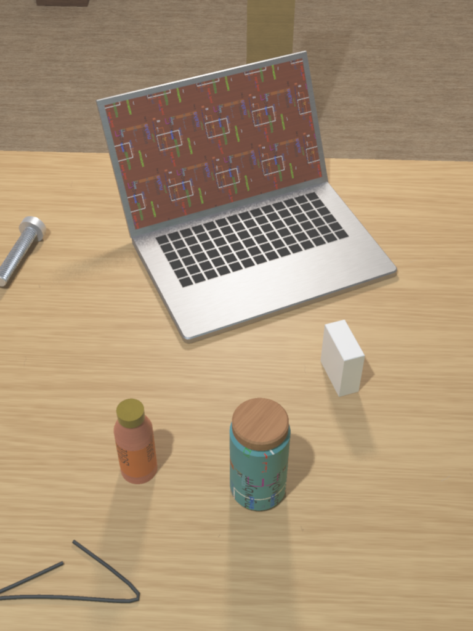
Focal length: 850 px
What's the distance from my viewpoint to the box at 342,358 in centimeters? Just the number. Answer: 102.4
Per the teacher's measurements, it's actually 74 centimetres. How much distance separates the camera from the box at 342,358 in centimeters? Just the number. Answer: 74
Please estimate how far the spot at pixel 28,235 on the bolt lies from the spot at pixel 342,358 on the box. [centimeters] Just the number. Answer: 36.6
